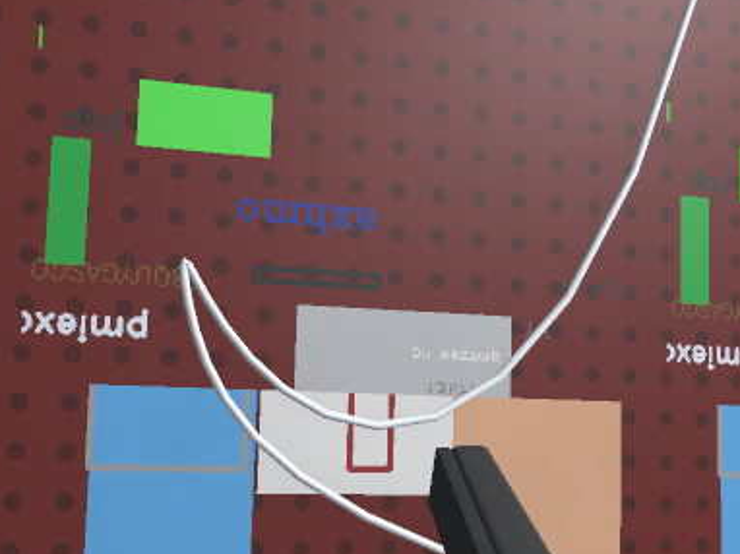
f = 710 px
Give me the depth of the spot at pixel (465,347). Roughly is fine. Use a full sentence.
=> The distance from the camera to the spot at pixel (465,347) is 0.27 metres.
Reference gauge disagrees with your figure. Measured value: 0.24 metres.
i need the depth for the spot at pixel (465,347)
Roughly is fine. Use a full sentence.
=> The scene depth at the spot at pixel (465,347) is 0.24 metres.
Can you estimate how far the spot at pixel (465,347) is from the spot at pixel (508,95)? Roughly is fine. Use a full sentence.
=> Measured in 3D, the distance from the spot at pixel (508,95) to the spot at pixel (465,347) is 0.09 metres.
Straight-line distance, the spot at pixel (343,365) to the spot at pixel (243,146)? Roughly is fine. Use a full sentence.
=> Going straight from the spot at pixel (343,365) to the spot at pixel (243,146) covers 0.08 metres.
